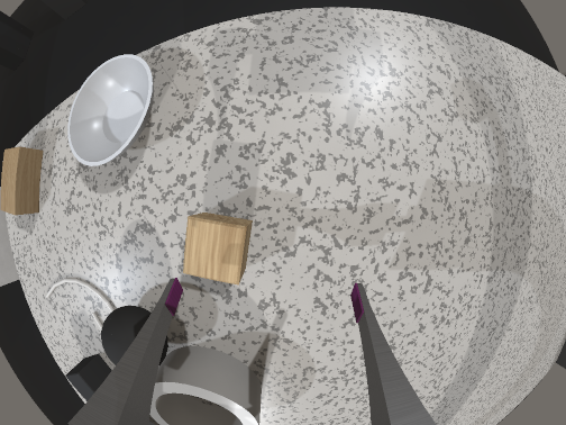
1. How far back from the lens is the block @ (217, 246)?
about 12 cm
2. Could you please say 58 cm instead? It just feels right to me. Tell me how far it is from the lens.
about 12 cm
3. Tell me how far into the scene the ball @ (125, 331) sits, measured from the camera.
about 11 cm
